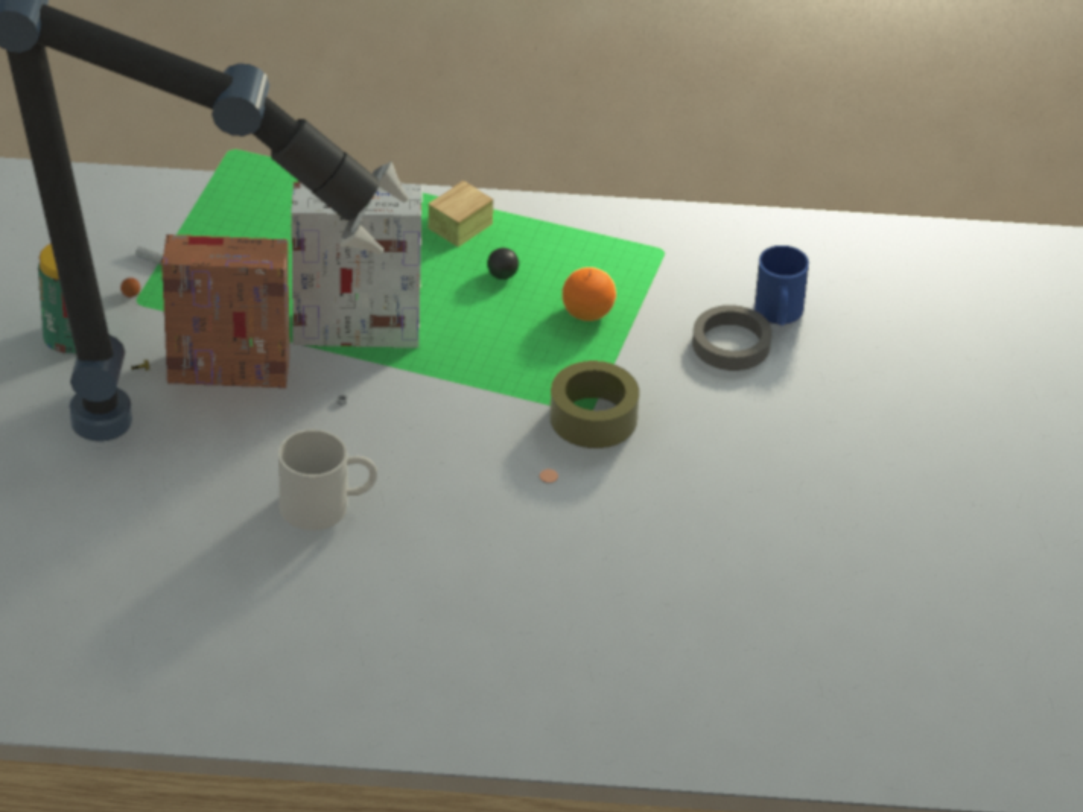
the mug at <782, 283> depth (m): 4.72
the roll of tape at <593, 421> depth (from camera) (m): 4.56
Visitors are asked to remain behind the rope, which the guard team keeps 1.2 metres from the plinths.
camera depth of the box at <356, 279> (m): 4.64
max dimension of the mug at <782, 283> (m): 0.1
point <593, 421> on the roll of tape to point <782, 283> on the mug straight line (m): 0.34
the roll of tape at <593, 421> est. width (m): 0.11
